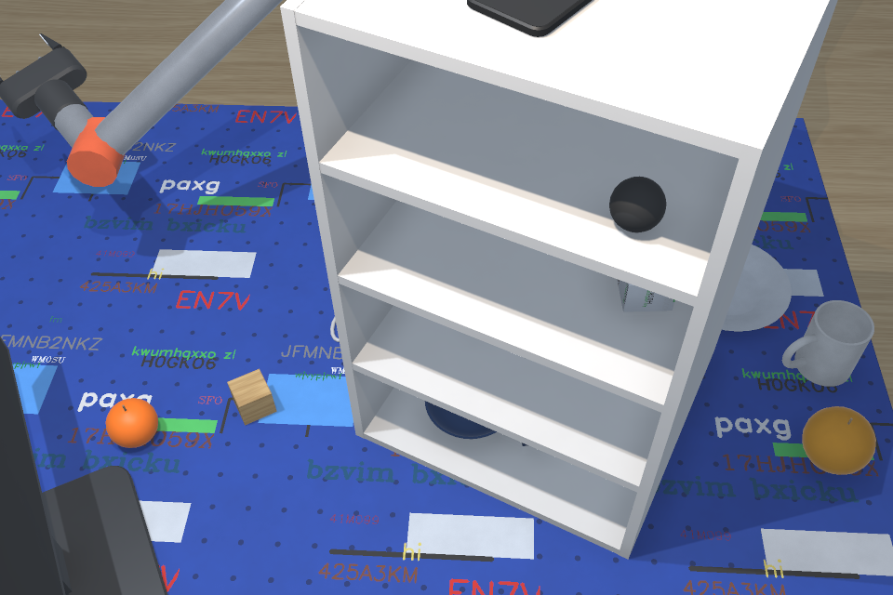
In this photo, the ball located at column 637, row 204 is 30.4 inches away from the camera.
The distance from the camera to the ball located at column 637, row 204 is 30.4 inches.
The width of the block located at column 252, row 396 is 1.9 inches.
